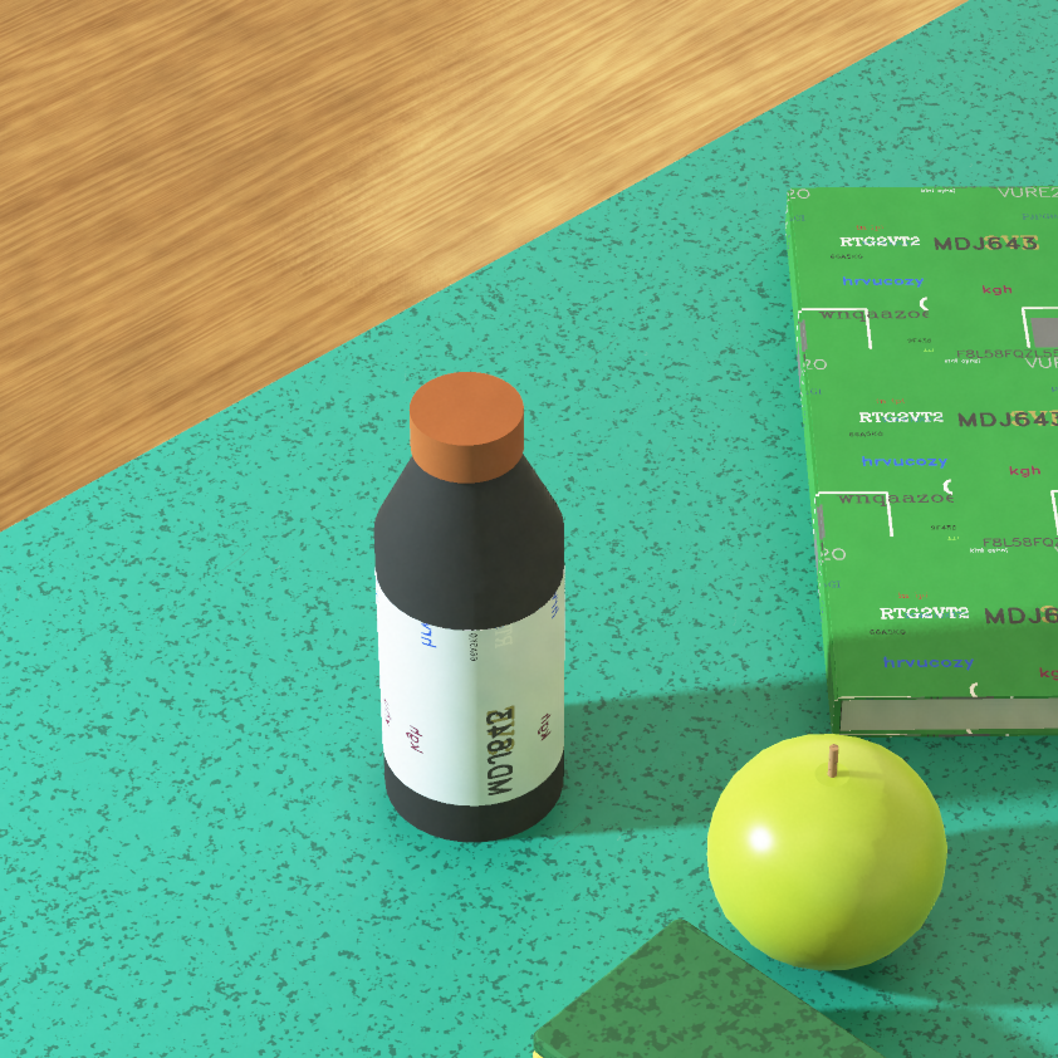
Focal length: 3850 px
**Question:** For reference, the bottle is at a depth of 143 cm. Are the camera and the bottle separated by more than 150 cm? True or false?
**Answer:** False

